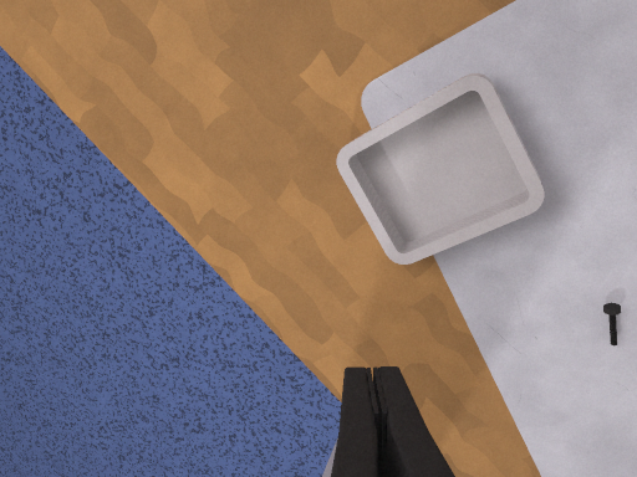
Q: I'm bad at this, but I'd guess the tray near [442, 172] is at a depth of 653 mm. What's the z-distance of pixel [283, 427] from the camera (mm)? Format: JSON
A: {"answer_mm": 1573}
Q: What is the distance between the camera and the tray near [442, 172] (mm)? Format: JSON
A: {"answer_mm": 318}
